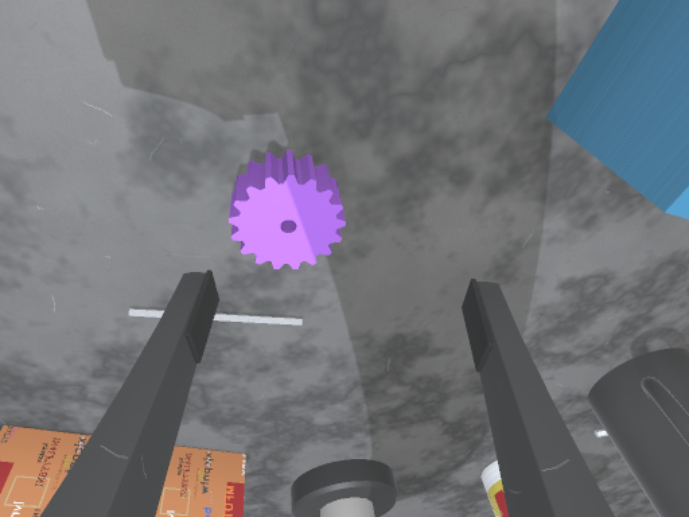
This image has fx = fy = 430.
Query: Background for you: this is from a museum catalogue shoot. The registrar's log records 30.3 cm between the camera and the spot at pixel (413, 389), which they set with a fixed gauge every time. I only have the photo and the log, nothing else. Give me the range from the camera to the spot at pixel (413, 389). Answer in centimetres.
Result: From what you told me, 30.3 cm.
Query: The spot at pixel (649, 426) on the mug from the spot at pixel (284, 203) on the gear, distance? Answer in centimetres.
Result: Straight line: 29.3 cm.
